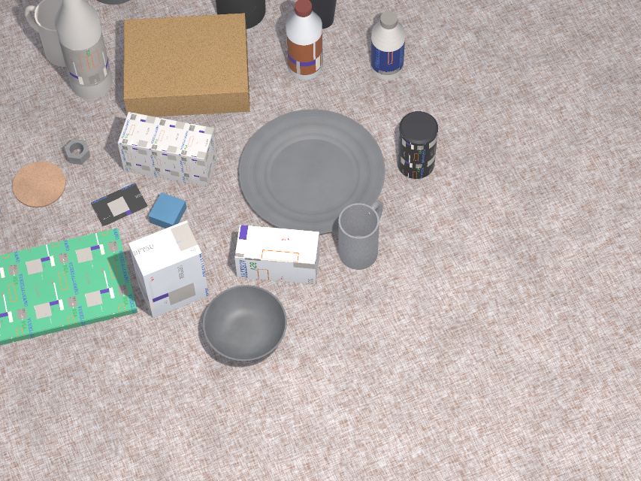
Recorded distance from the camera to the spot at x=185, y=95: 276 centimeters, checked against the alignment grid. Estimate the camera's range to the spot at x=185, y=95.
276 centimeters

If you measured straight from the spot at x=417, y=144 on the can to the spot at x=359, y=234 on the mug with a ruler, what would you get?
about 18 centimeters

